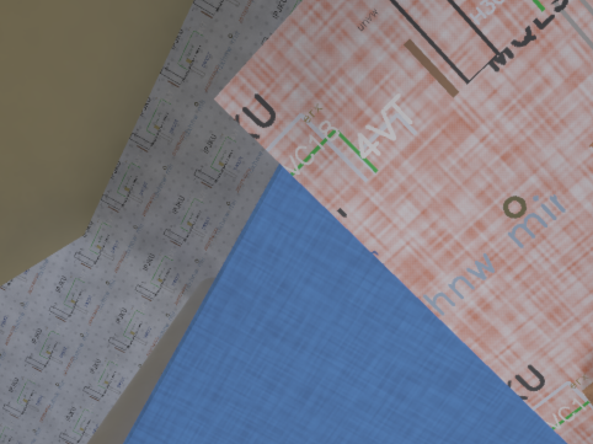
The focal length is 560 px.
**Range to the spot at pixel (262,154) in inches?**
45.9 inches

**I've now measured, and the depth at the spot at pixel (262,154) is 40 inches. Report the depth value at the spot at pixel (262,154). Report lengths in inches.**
40 inches

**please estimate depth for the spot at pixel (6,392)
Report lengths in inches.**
47.1 inches

